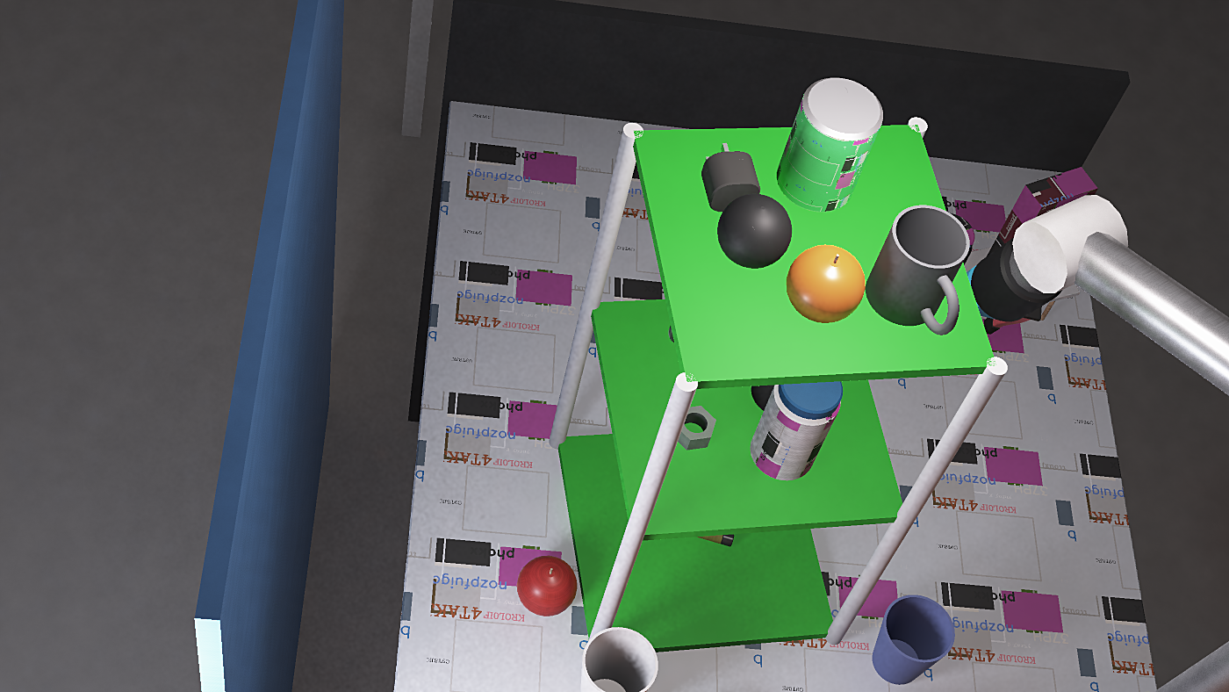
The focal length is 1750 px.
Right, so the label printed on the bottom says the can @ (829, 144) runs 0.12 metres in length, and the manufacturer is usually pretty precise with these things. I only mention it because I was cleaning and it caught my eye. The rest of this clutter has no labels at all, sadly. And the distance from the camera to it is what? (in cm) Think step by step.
Physical size = 12.0 cm (as stated)
Endpoints: (806, 209), (853, 80)
Size in the image = √((853 − 806)² + (209 − 80)²) = 137 px
Depth = focal length × physical size ÷ size in the image = 1750 × 12.0 ÷ 137 = 153.3 cm
